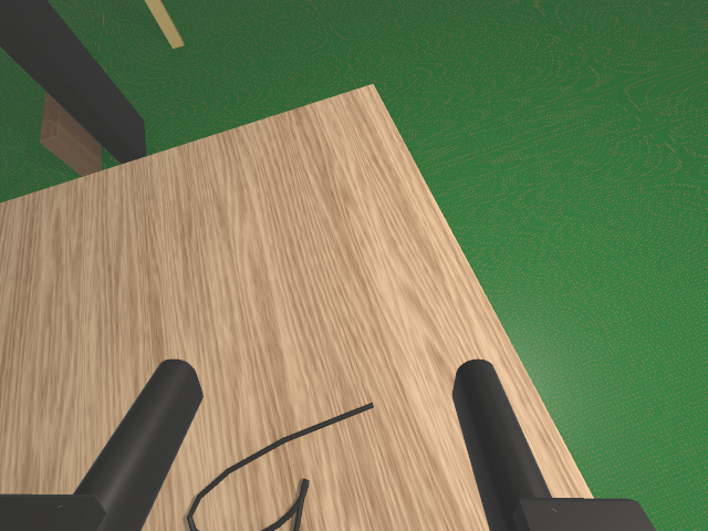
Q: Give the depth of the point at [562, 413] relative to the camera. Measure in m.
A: 1.049 metres.
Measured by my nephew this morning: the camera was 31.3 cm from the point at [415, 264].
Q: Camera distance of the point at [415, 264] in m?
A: 0.313 metres.
